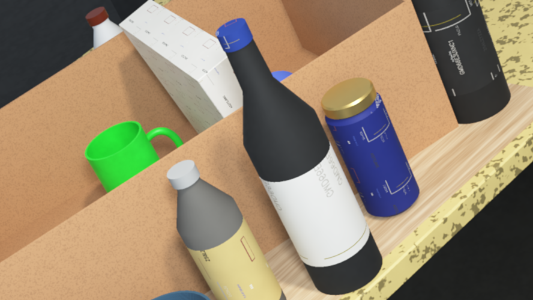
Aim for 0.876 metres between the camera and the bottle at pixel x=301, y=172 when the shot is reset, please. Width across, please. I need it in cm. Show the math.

Depth ~ 104.0 cm
Opposite edges: (257, 173), (327, 138)
Span in the image = sqrt((327 - 257)**2 + (173 - 138)**2) = 78 px
Focal length ~ 1080 px
Real span = depth * span in the image / focal length = 104.0 * 78 / 1080 = 7.5 cm
